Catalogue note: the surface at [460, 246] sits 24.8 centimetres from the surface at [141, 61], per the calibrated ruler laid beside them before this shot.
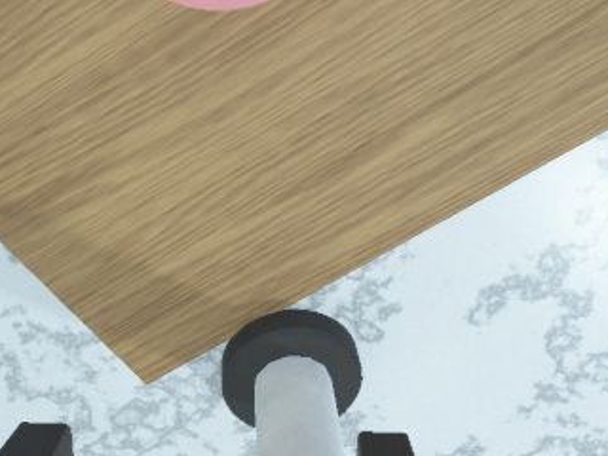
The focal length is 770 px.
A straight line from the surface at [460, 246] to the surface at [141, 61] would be 24.8 centimetres long.
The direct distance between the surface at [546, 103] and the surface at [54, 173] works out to 30.9 centimetres.
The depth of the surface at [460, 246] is 53.5 centimetres.
